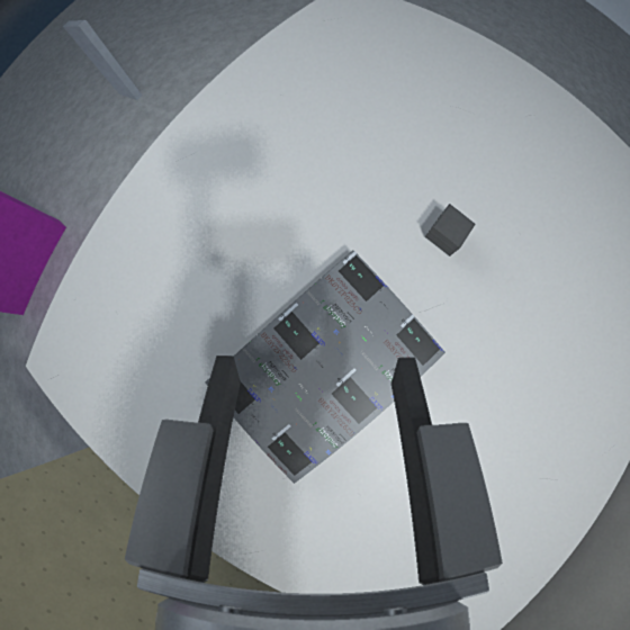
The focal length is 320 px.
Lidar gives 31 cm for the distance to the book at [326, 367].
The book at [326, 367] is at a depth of 31 cm.
